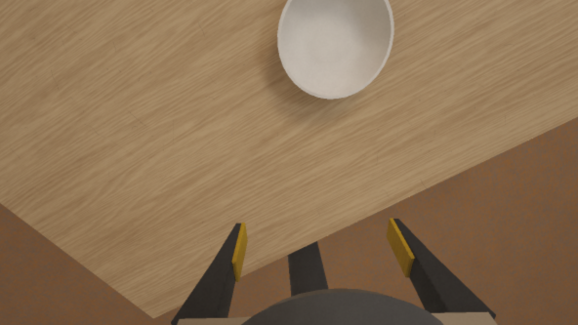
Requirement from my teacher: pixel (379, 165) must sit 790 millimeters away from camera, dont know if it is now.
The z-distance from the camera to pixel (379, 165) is 343 millimeters.
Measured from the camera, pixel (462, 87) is 306 millimeters away.
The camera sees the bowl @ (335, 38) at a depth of 270 millimeters.
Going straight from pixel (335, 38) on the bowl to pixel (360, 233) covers 1436 millimeters.
